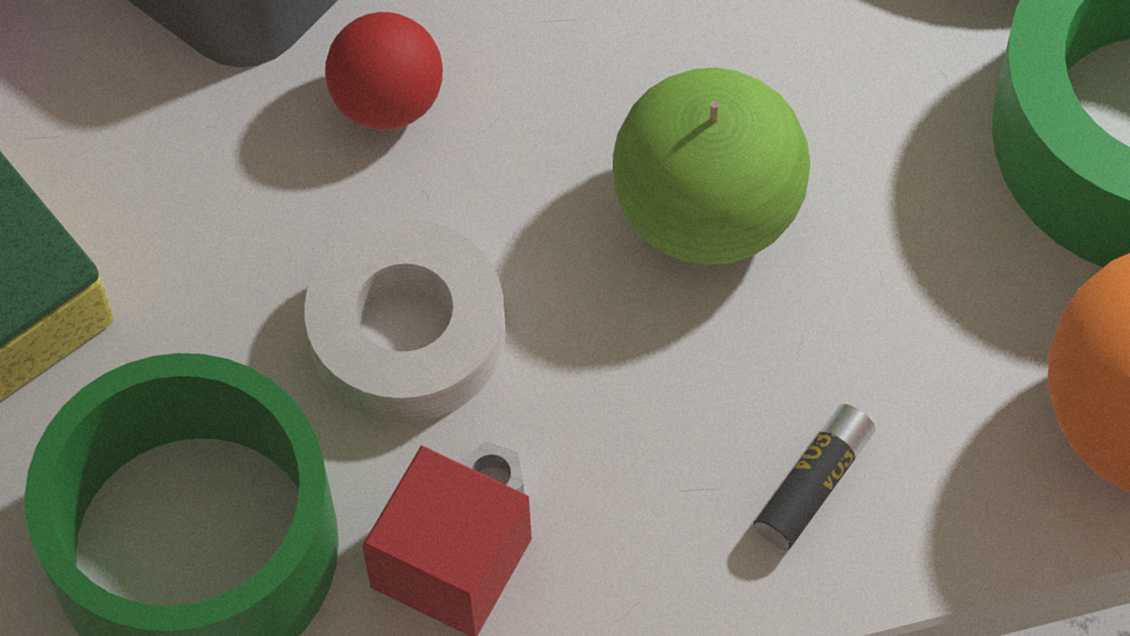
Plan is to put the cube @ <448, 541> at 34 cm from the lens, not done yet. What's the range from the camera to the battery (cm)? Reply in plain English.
About 93.7 cm from the camera.

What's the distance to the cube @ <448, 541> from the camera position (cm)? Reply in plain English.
90.4 cm.

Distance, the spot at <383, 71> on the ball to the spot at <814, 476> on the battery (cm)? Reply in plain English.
I get 19.6 cm.

